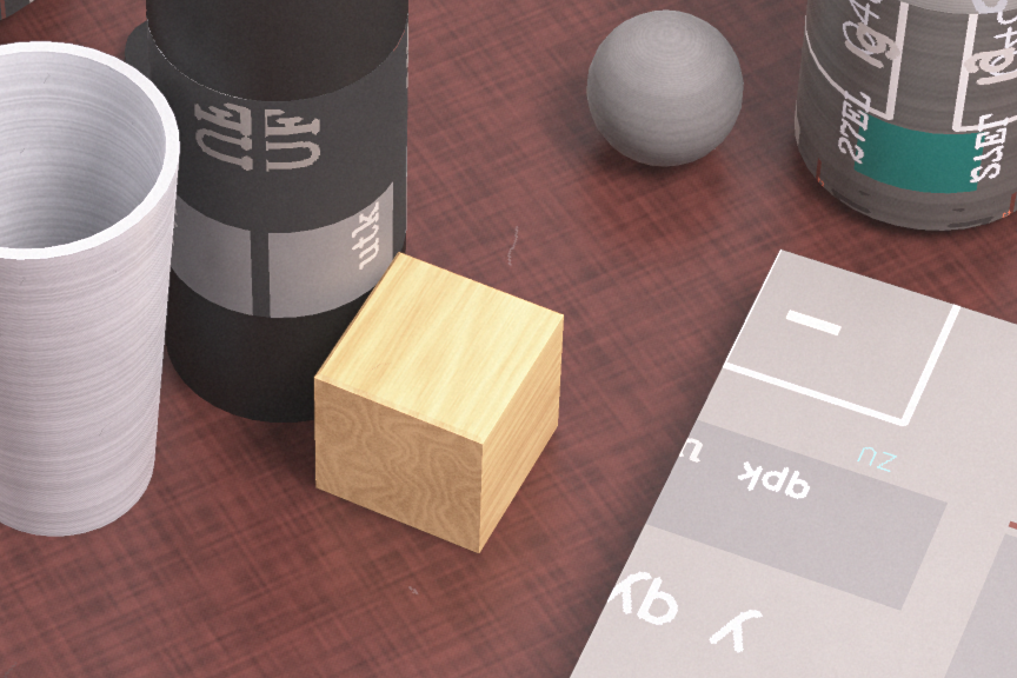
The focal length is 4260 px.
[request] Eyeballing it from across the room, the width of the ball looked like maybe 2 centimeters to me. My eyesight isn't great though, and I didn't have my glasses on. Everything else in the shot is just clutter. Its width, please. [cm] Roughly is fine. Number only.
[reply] 4
